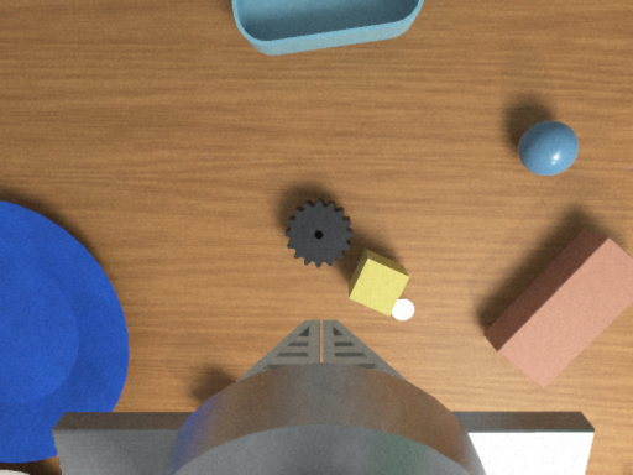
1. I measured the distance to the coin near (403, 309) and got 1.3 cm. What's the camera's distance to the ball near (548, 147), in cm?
31.6 cm.
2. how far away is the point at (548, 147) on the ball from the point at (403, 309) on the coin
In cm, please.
16.5 cm.
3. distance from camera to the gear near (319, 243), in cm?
35.3 cm.
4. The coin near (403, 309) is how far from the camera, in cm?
Roughly 38.1 cm. The 1.3 cm figure must have the wrong number or unit.
